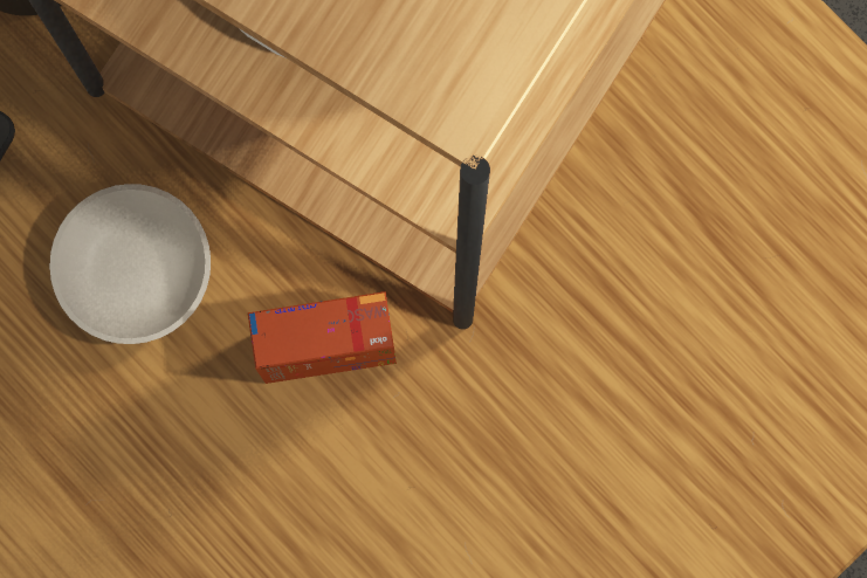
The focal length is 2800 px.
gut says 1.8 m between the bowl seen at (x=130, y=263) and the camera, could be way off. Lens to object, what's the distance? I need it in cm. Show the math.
Actual size ≈ 8.5 cm
Edge pixels: (50, 263), (210, 263)
Apparent size = 210 - 50 = 160 px
Depth = focal length × actual size / apparent size = 2800 × 8.5 / 160 = 148.8 cm
